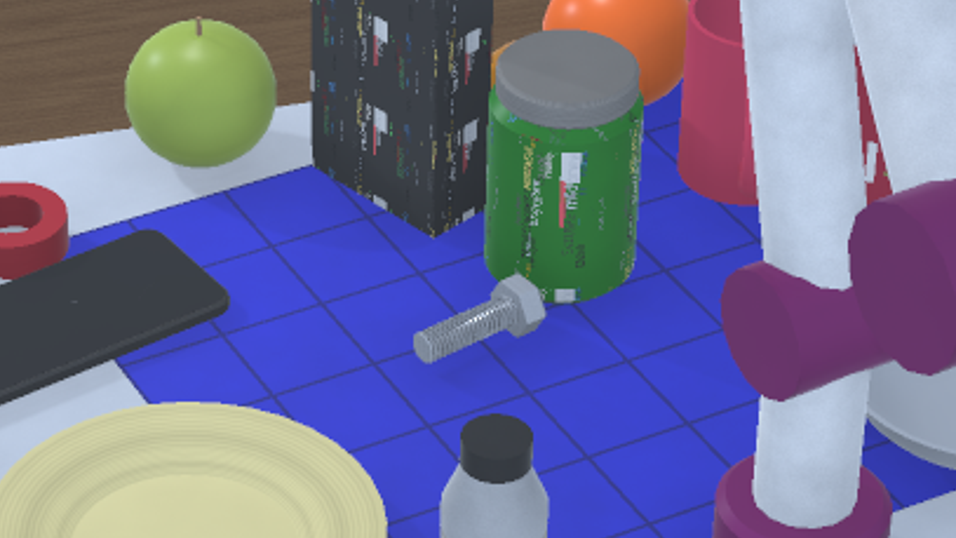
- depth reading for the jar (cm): 175
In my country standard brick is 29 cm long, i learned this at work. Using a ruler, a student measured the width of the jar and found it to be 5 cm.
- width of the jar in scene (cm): 5
